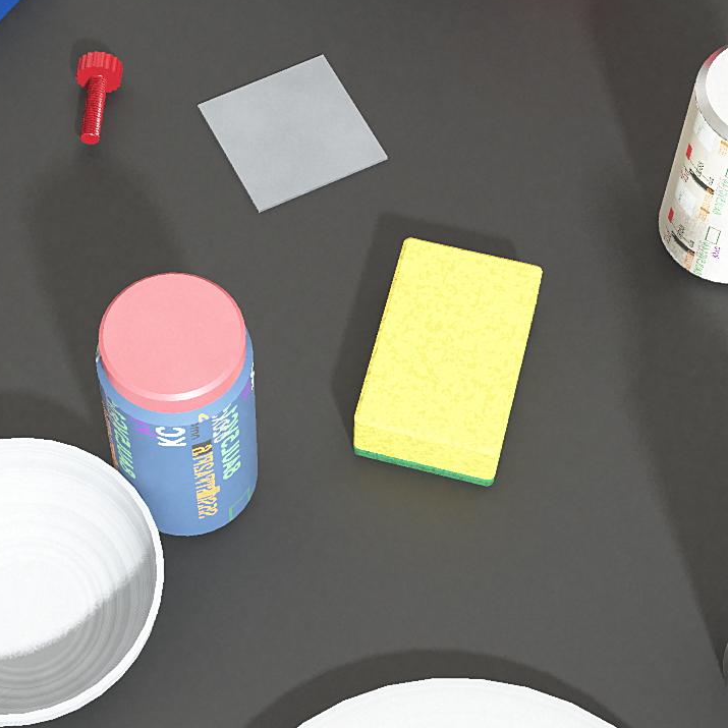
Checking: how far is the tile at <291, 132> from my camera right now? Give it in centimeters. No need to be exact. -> The camera is separated from the tile at <291, 132> by 107 cm.
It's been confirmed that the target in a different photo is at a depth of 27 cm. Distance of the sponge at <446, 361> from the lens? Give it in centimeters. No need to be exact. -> The camera is separated from the sponge at <446, 361> by 96 cm.
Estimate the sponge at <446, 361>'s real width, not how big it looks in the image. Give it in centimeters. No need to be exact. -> The span of the sponge at <446, 361> from edge to edge is 7 cm.
